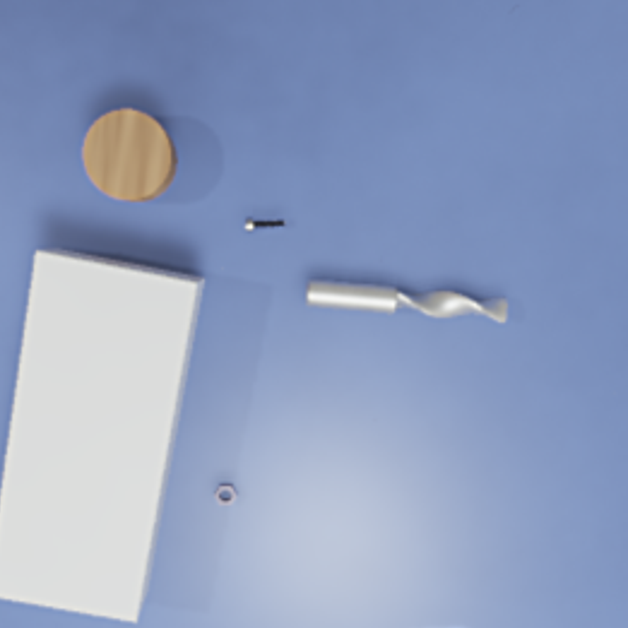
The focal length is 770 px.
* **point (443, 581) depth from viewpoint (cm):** 38.5
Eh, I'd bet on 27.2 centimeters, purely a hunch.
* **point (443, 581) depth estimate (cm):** 38.5
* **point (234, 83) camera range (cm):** 35.6
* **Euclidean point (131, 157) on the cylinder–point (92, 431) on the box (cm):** 12.1
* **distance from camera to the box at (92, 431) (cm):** 33.5
